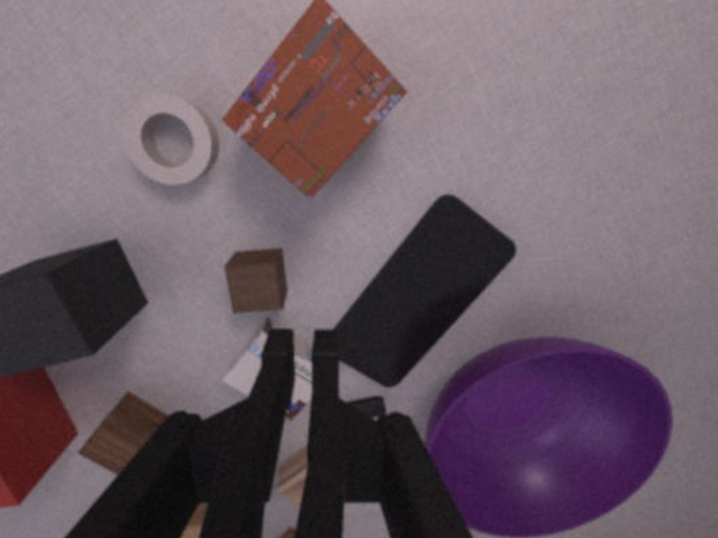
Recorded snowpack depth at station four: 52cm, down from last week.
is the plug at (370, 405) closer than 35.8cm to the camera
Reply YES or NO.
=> YES
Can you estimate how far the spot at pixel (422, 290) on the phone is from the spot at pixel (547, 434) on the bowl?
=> Straight line: 19.3cm.
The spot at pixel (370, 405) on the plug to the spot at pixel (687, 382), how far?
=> Around 29.2cm.
